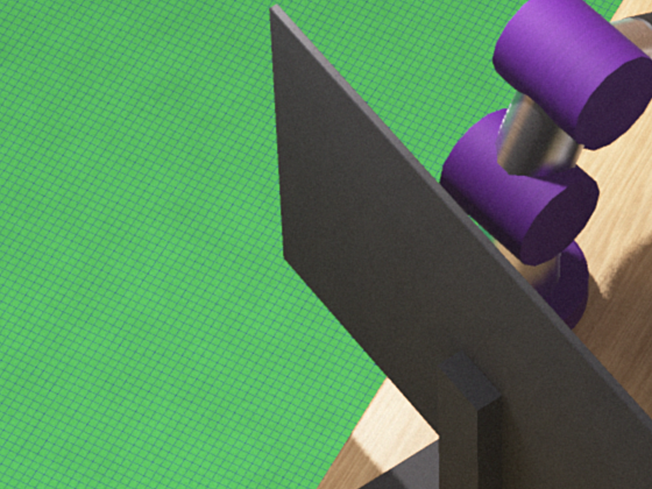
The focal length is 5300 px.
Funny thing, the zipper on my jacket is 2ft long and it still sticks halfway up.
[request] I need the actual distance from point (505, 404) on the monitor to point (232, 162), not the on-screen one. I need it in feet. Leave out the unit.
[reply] 5.2
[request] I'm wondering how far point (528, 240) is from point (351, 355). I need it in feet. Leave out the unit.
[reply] 3.9
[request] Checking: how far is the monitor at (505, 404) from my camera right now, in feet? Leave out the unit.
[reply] 14.2
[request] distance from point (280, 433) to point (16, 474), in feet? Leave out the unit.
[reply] 0.9
